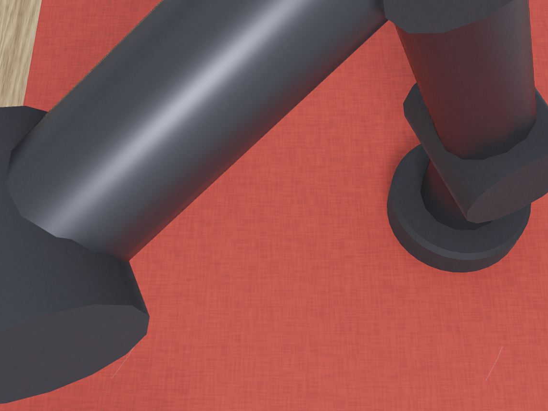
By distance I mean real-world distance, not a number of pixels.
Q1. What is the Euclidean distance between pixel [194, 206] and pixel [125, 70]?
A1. 379 mm.

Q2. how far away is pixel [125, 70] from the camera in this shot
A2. 280 mm.

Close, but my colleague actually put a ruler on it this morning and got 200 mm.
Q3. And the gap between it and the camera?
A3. 200 mm.

